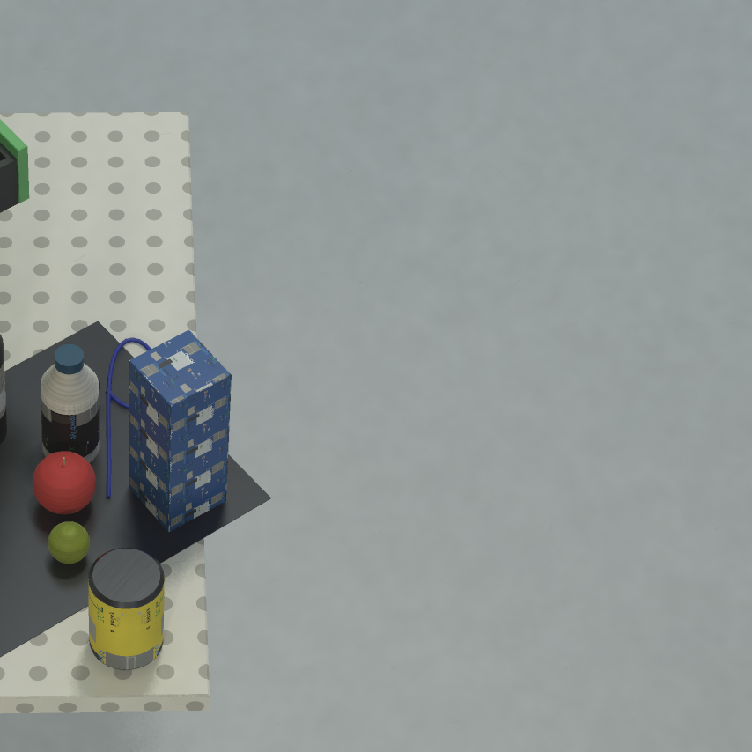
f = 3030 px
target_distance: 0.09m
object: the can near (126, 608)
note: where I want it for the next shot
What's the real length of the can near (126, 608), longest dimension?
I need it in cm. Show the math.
Depth ≈ 297.3 cm
Endpoints: (126, 548), (126, 669)
Apparent size = 669 - 548 = 121 px
True size = depth · apparent size / focal length = 297.3 · 121 / 3030 = 11.9 cm
